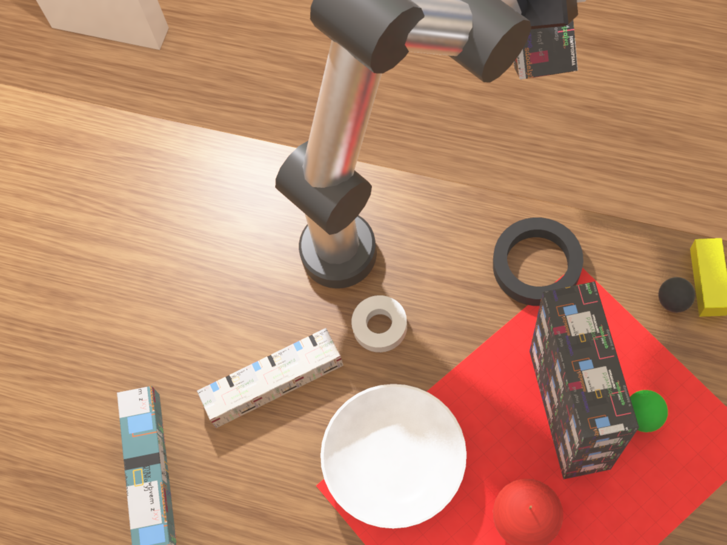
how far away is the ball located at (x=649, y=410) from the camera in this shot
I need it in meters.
1.21 meters
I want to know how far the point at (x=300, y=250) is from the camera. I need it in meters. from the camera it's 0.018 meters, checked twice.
It looks closer to 1.33 meters, so I'd double-check that 0.018 meters.
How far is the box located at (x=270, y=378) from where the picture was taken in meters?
1.27 meters
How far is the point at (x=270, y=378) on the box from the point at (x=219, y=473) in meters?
0.13 meters
